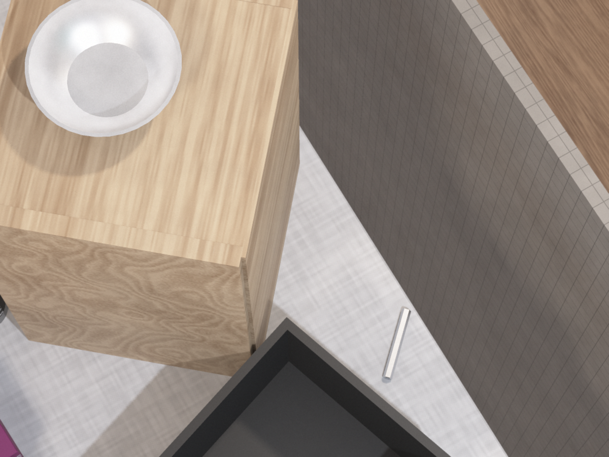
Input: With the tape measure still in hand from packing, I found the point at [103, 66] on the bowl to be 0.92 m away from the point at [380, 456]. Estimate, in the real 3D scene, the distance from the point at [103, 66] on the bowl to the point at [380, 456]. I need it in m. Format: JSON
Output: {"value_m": 0.92}
